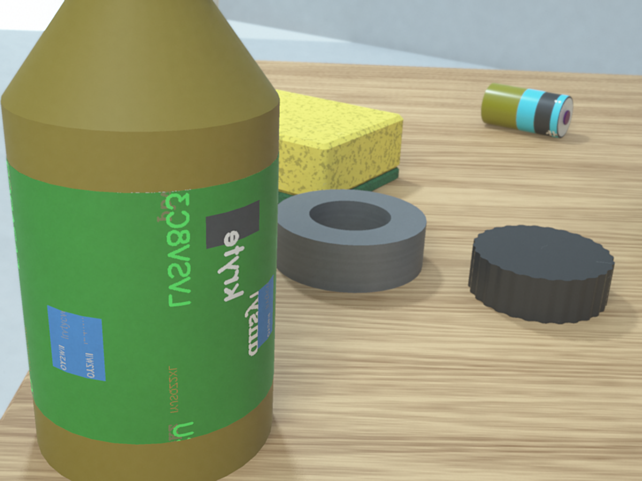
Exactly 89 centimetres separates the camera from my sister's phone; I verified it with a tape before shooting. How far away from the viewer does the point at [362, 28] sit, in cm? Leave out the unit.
464.2
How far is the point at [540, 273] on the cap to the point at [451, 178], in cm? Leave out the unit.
15.1
